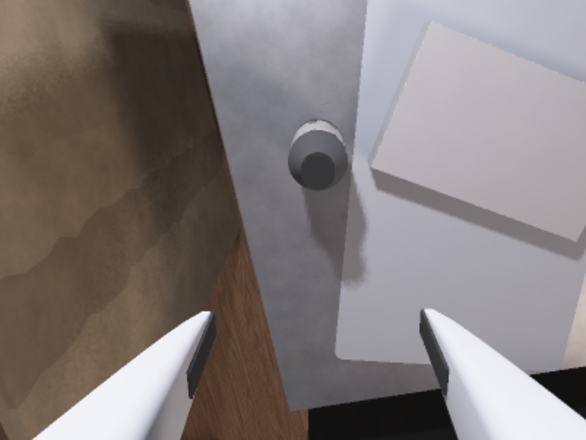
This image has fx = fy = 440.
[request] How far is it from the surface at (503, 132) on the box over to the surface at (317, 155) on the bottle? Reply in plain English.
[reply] ~8.4in
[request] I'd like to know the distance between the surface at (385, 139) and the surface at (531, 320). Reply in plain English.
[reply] The distance is about 12.4in.
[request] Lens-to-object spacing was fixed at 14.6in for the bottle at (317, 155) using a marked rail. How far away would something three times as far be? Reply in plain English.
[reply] Going by the figure you gave, it's 43.8in.
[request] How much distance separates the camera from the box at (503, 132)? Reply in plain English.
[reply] The depth is 17.5in.
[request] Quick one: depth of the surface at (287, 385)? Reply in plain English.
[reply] It's 24.2in away.
